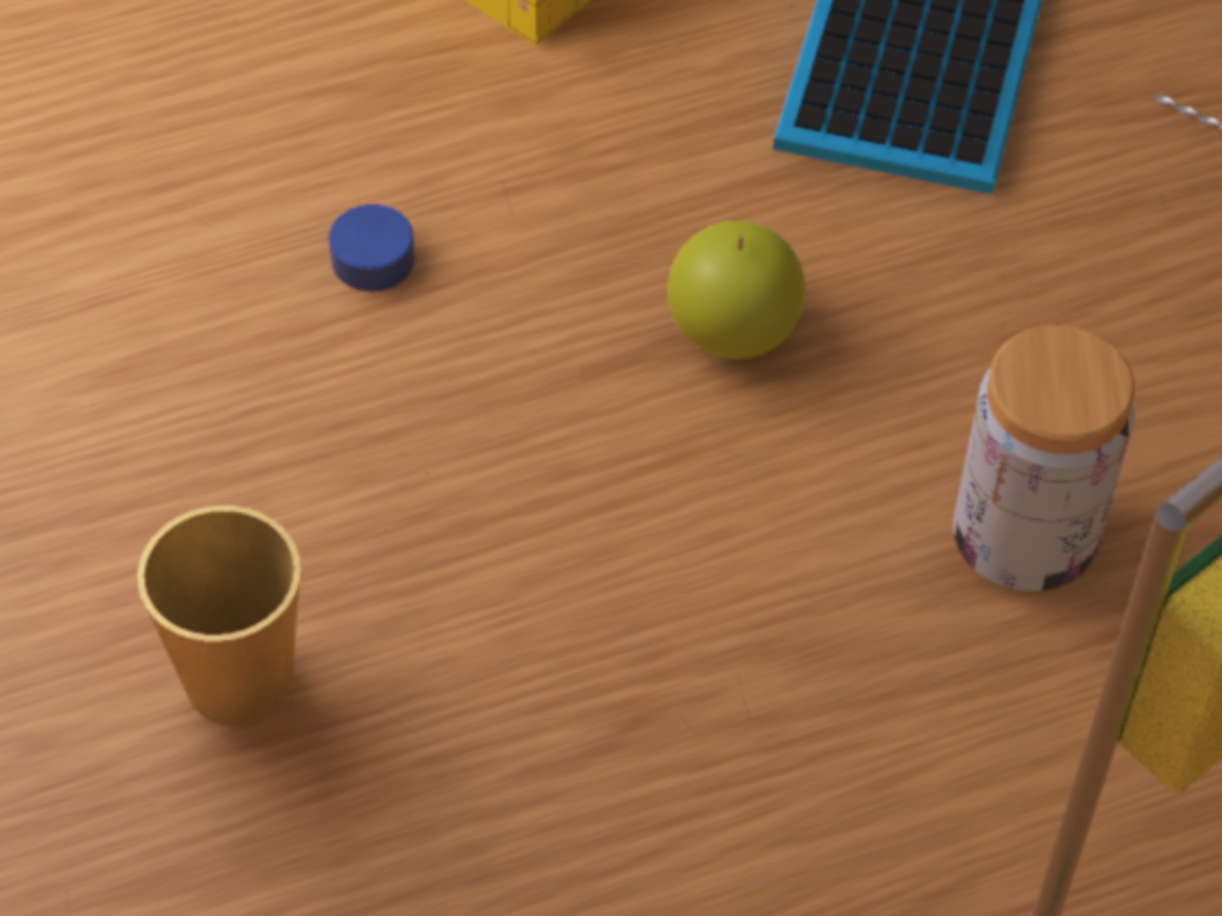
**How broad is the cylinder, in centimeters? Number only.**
5

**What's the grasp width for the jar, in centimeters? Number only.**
7

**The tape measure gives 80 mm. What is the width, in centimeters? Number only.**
8

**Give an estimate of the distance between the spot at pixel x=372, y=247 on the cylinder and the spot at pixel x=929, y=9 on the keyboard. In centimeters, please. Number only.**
40

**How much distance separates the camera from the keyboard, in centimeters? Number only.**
182

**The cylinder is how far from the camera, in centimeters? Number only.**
171

